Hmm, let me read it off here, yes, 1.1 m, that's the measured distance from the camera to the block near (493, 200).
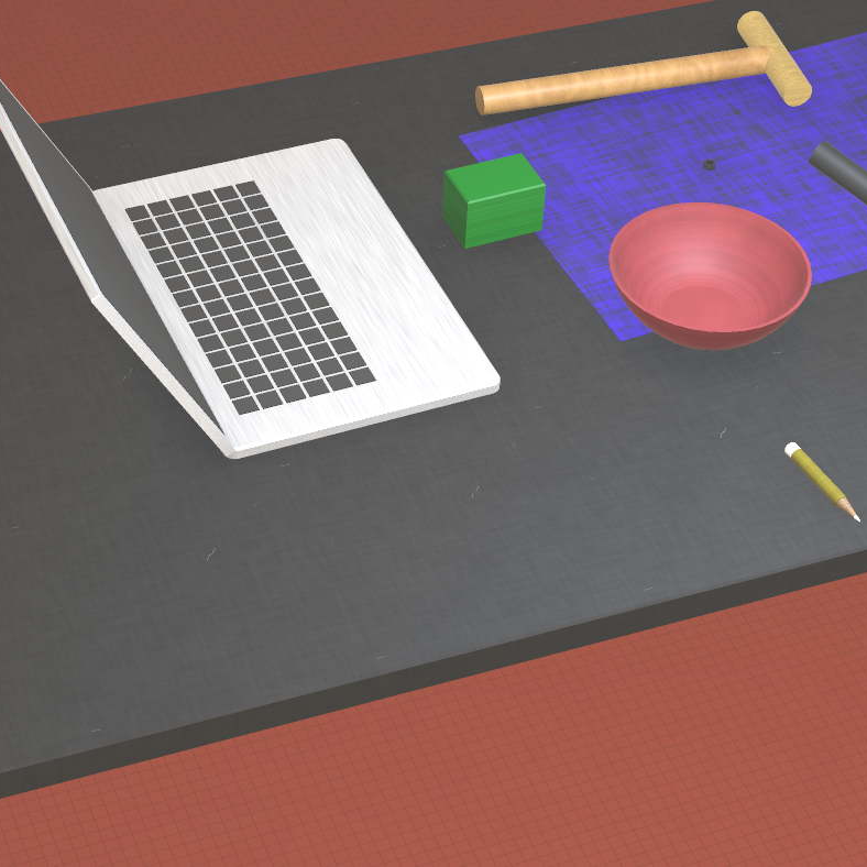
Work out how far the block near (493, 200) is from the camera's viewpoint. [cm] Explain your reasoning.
Depth = 110.0 cm, as given
So the depth is 110.0 cm.
